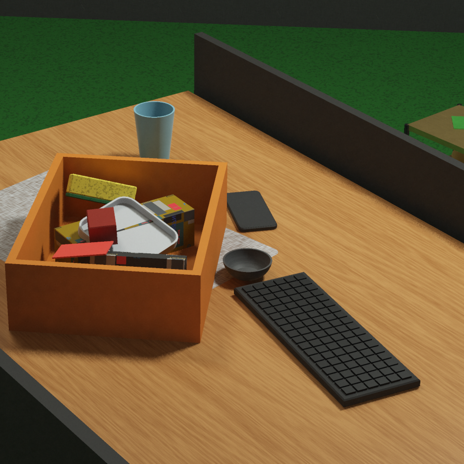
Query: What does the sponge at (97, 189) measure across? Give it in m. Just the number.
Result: 0.04
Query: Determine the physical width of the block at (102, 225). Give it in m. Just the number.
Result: 0.05
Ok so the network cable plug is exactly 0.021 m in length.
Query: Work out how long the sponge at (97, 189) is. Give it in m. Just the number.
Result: 0.11
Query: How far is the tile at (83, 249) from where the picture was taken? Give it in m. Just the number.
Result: 2.43
